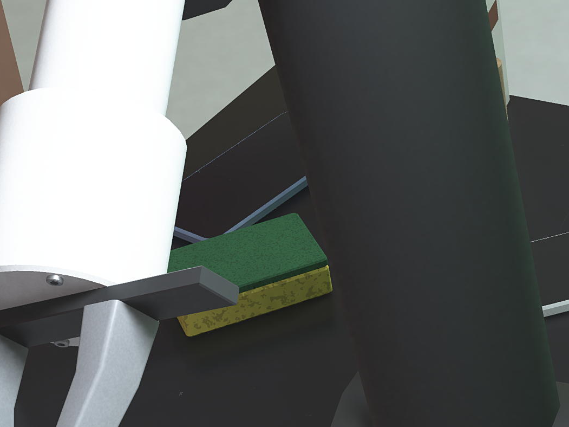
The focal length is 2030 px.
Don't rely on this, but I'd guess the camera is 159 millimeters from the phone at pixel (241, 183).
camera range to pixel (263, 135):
1454 millimeters
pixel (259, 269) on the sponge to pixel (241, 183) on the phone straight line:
140 millimeters
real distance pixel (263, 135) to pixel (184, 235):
127 millimeters
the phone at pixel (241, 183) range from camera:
1402 millimeters
